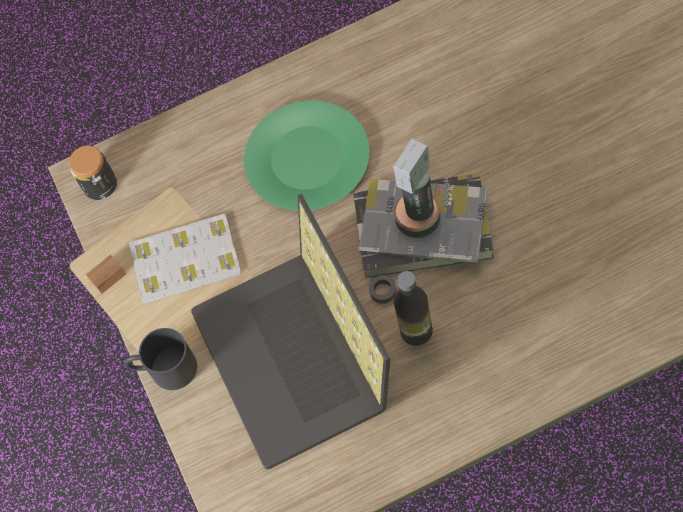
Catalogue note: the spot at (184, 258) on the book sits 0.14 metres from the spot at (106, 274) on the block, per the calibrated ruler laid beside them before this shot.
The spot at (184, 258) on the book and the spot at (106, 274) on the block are 0.14 metres apart.
